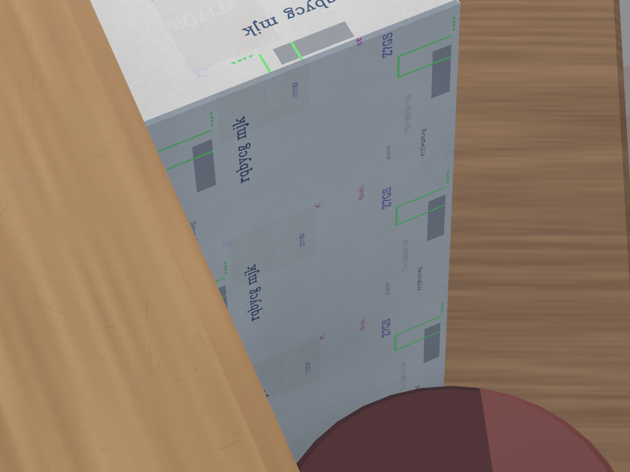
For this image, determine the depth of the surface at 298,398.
62.6 cm

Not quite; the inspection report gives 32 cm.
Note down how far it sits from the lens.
32 cm

